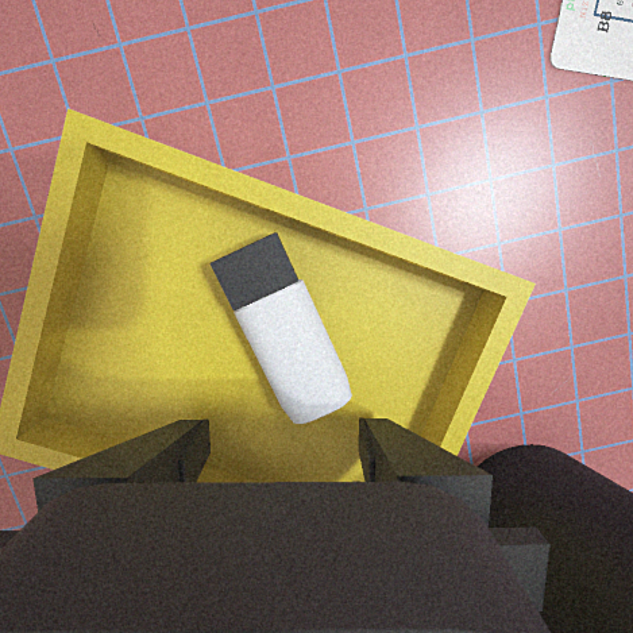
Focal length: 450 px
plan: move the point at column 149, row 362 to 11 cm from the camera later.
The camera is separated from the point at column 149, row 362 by 14.1 cm.
